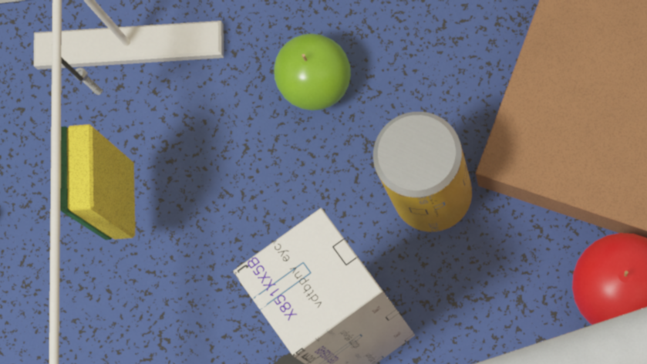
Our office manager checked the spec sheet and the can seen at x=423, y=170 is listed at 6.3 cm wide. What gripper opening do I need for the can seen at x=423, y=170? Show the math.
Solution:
Physical span ≈ 6.3 cm (as stated)
No estimate is needed, so the answer is 6.3 cm.
